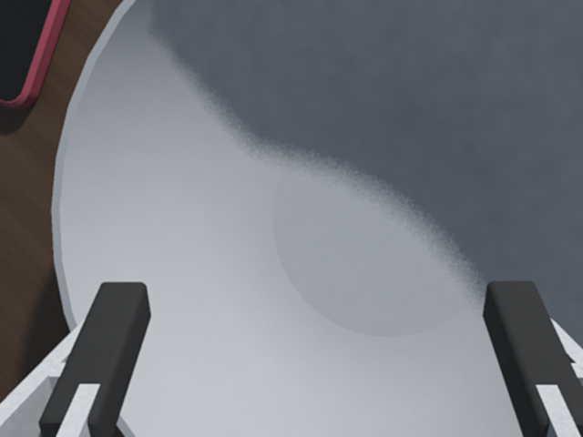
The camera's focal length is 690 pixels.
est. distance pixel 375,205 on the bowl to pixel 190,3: 0.08 meters
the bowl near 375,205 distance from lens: 0.22 meters
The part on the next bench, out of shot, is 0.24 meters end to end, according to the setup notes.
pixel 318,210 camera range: 0.22 meters
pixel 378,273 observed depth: 0.22 meters
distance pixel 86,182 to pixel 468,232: 0.12 meters
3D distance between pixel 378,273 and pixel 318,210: 0.03 meters
